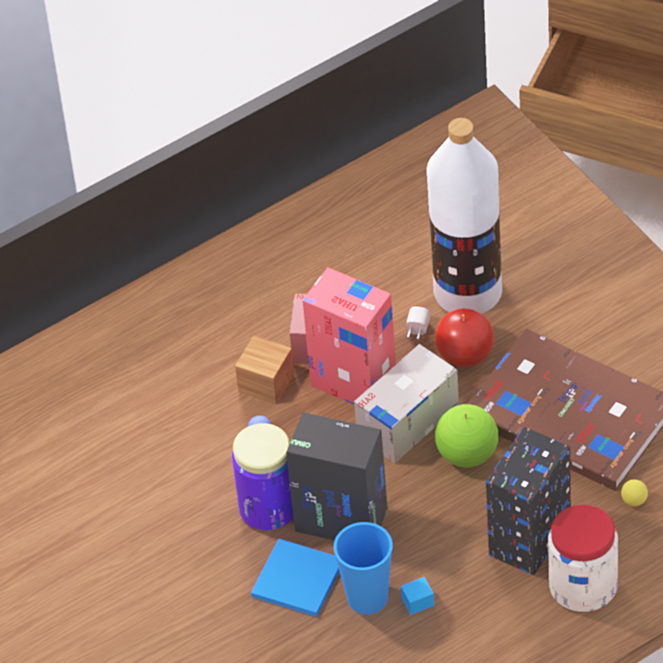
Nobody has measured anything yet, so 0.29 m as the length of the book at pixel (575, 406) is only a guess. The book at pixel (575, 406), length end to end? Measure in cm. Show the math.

Distance from the camera ≈ 459.2 cm
Endpoints: (492, 371), (648, 445)
Size in the image = √((648 − 492)² + (445 − 371)²) = 173 px
Focal length ≈ 3680 px
Physical size = distance from the camera × size in the image ÷ focal length = 459.2 × 173 ÷ 3680 = 21.6 cm
